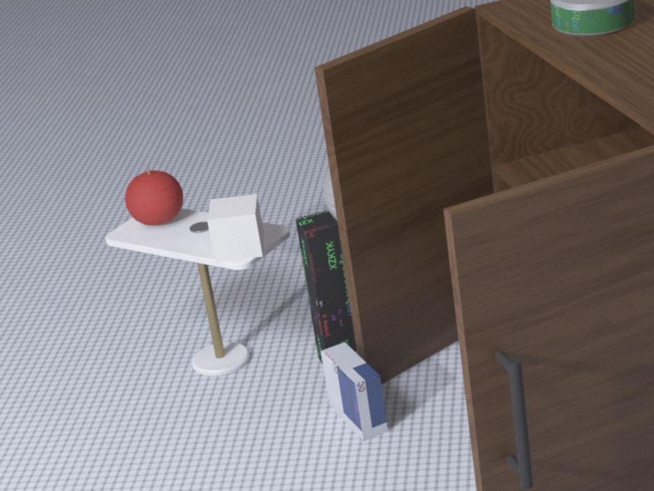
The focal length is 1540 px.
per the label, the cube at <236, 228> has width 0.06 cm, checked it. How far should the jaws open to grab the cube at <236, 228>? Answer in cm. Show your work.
0.06 cm can't be right, so I'll go by the picture.
Distance ~ 166.0 cm
Endpoints: (209, 231), (262, 224)
Size in the image = sqrt((262 - 209)**2 + (231 - 224)**2) = 53 px
True size = distance * size in the image / focal length = 166.0 * 53 / 1540 = 5.7 cm
